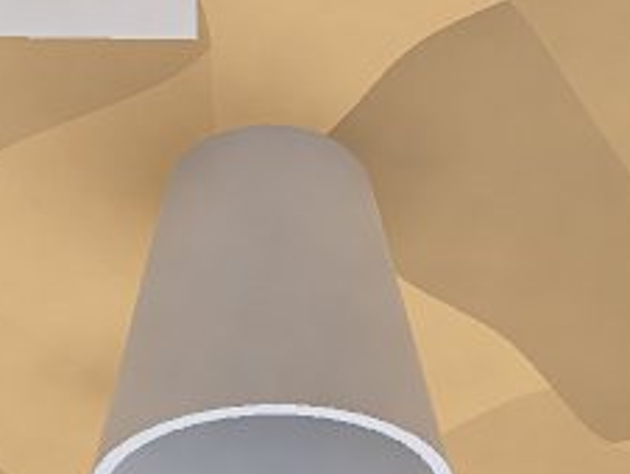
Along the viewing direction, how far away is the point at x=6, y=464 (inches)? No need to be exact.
15
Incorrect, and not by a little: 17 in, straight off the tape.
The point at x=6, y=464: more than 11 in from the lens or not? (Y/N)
Y
